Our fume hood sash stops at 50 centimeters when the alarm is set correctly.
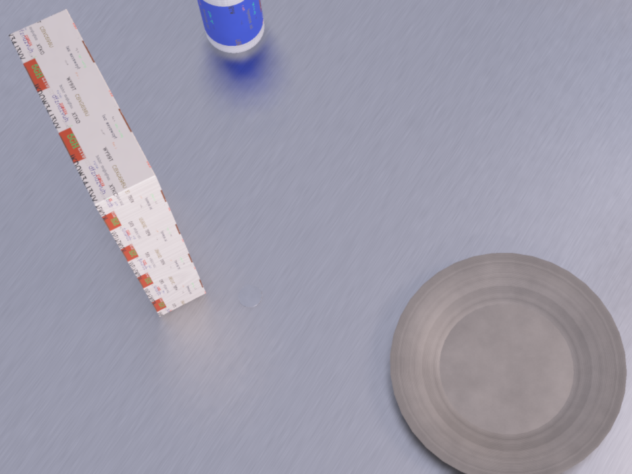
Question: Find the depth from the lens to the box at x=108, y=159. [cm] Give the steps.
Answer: Actual size ~ 5.4 cm
Edge pixels: (80, 177), (139, 147)
Size in the image = sqrt((139 - 80)**2 + (177 - 147)**2) = 66 px
Focal length ~ 1130 px
Distance from the camera = focal length * actual size / size in the image = 1130 * 5.4 / 66 = 92.5 cm
